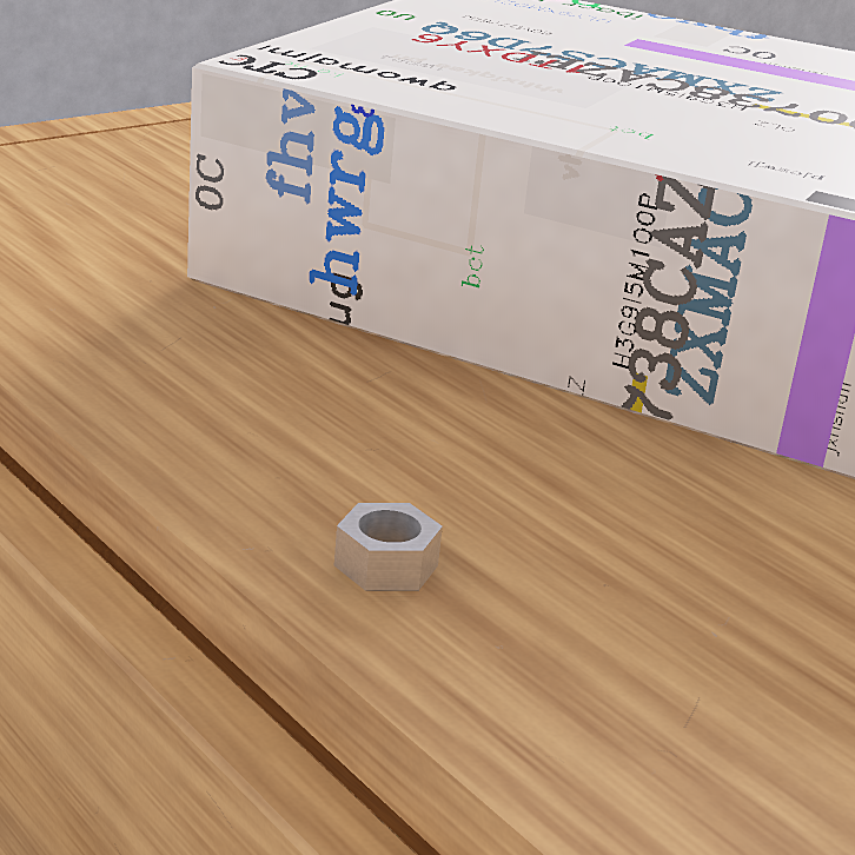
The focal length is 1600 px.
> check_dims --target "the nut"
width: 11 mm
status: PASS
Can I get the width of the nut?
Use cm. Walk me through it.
True span ≈ 1.1 cm (as stated)
No estimate is needed, so the answer is 1.1 cm.
